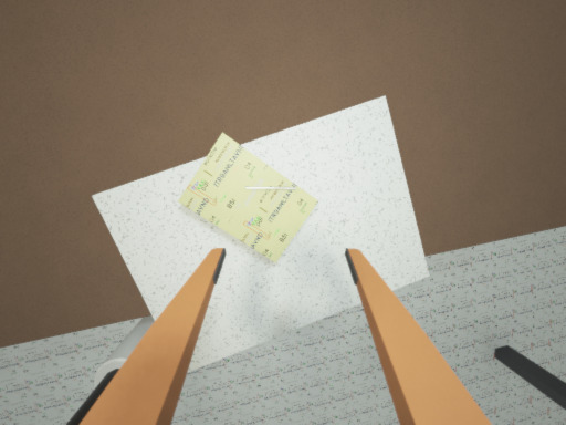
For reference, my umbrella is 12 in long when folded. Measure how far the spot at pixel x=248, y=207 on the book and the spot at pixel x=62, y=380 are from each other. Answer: 74 in
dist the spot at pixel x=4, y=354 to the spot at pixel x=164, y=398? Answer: 82 in
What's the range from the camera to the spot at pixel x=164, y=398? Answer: 3 in
